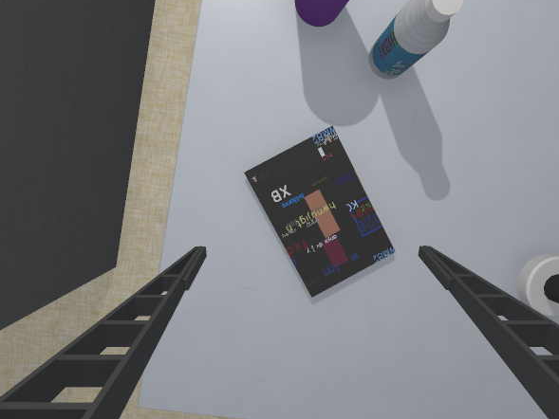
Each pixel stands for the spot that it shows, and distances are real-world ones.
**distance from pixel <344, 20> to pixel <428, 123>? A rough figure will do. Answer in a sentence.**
I get 0.18 metres.

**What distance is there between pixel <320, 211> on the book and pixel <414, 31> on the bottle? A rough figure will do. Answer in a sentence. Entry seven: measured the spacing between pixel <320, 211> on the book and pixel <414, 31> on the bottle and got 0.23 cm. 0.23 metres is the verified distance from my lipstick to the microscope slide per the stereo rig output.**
0.23 cm can't be right. It looks like about 0.23 metres.

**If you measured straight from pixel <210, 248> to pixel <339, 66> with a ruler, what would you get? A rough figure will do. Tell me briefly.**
Estimated: 0.3 metres.

